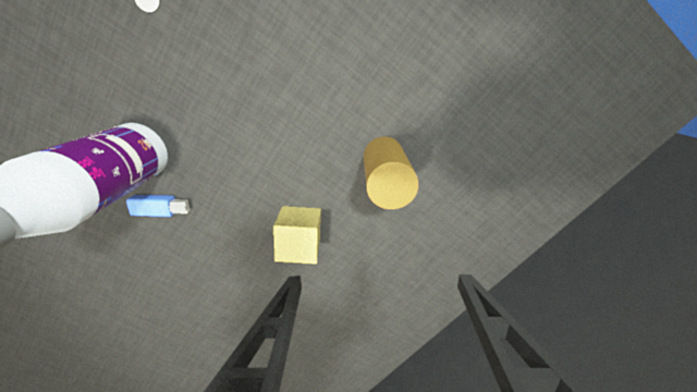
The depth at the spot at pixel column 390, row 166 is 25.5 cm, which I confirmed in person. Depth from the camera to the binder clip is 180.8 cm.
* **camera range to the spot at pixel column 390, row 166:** 25.5 cm.
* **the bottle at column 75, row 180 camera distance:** 22.9 cm.
